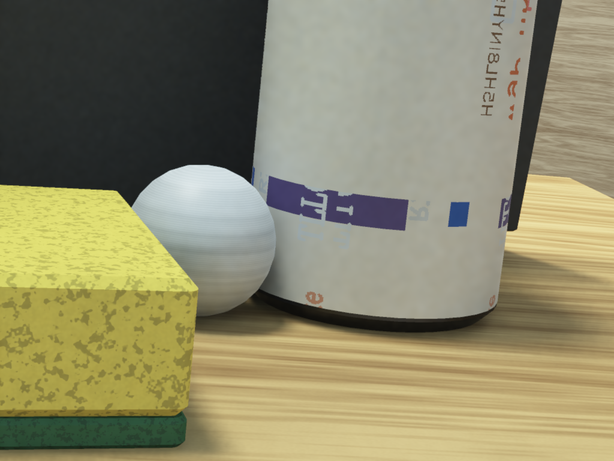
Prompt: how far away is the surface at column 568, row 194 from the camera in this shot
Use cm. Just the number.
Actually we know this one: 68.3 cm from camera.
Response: 68.3

